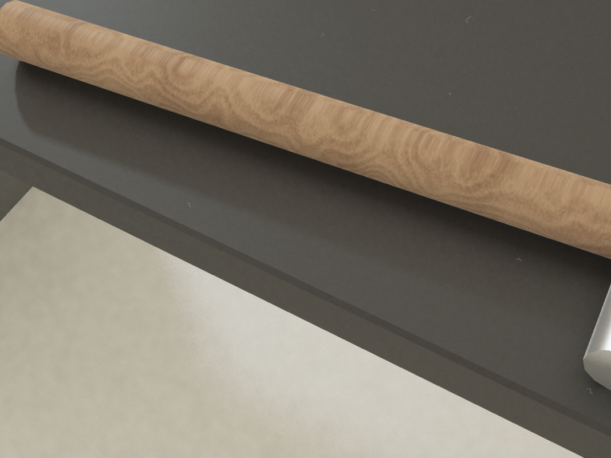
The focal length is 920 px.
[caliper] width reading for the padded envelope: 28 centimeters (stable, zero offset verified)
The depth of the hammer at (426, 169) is 33 centimeters.
